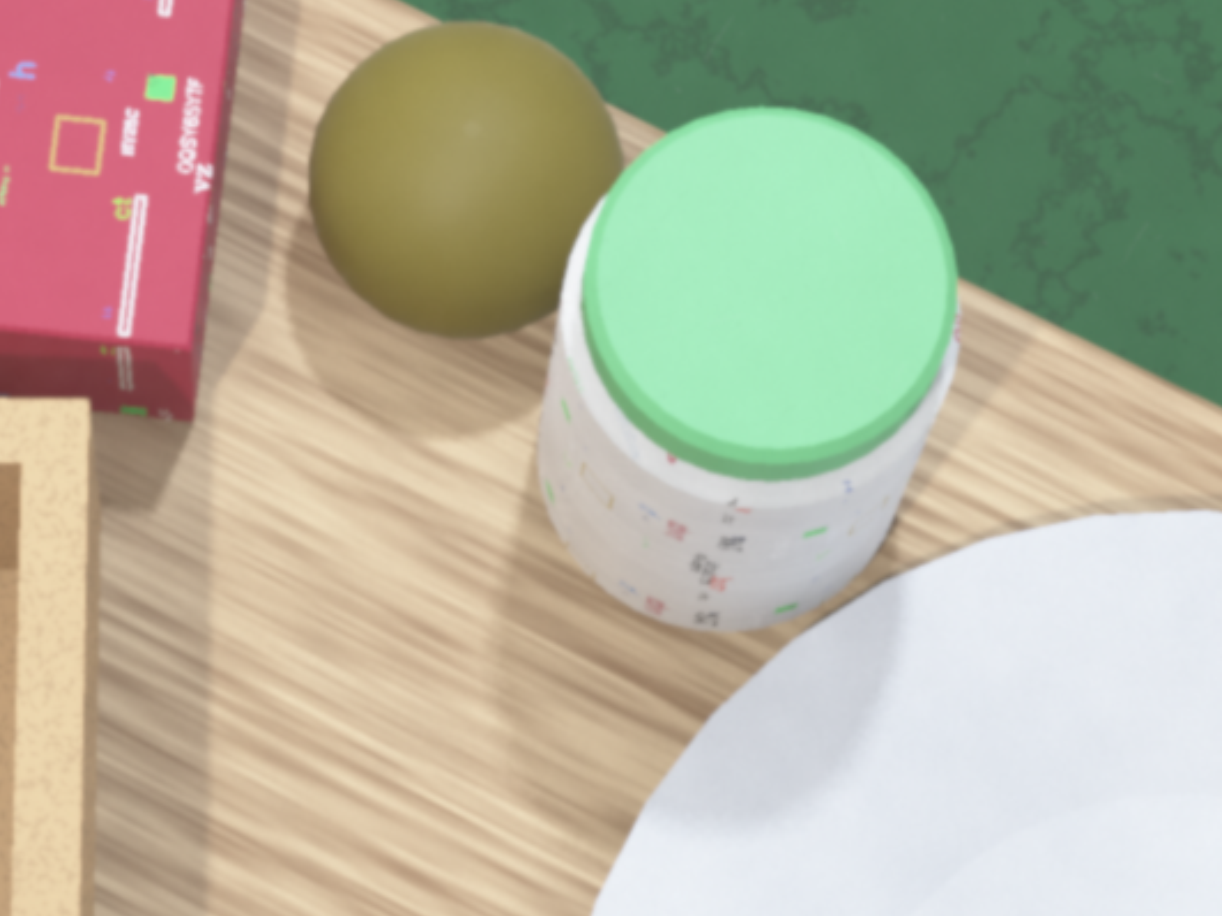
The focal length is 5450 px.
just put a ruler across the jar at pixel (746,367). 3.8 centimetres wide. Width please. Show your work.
Actual size: about 3.8 cm (your figure)
No estimate is needed, so the answer is 3.8 cm.
